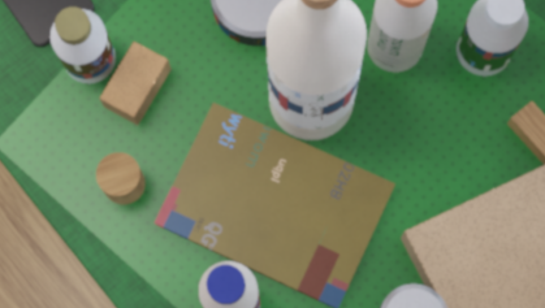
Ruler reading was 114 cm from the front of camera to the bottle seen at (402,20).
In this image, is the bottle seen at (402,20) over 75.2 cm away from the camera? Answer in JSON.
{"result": true}

